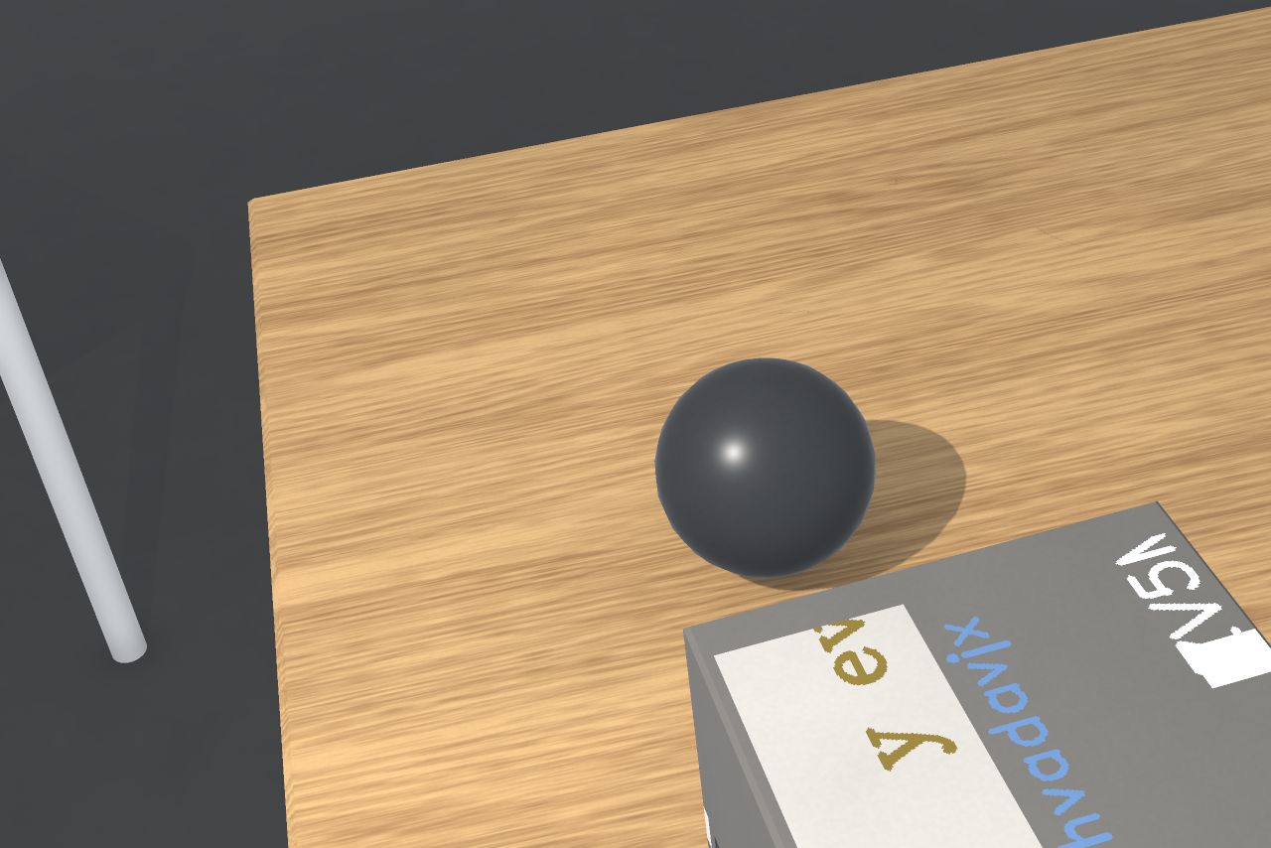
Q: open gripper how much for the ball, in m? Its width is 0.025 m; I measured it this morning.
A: 0.025
